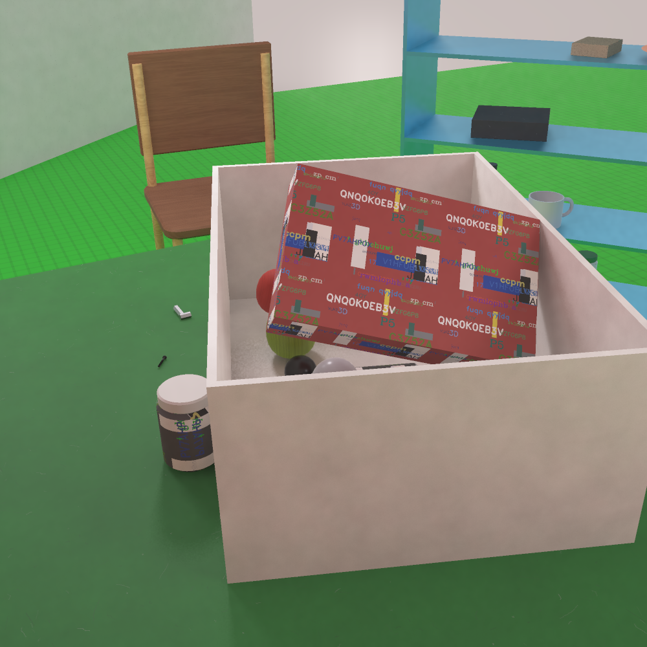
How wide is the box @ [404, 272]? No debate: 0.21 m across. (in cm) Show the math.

Physical size ≈ 21.0 cm (given)
There's nothing to calculate: the width is 21.0 cm.
